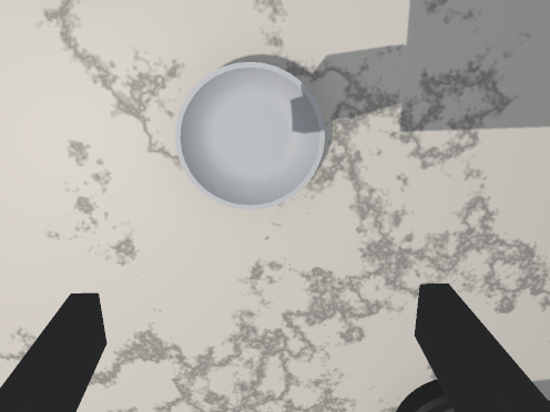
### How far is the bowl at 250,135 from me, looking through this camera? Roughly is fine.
~29 centimeters

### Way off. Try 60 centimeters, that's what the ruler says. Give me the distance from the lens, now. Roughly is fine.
60 centimeters

